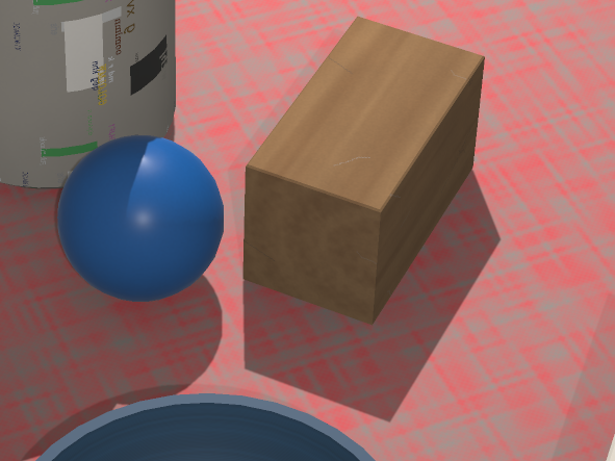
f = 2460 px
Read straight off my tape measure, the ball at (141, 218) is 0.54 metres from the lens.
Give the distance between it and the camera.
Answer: 0.54 metres
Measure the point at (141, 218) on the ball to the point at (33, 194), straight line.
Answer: About 0.06 metres
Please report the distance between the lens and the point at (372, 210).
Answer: About 0.539 metres
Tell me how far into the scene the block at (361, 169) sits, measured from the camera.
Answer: About 0.548 metres
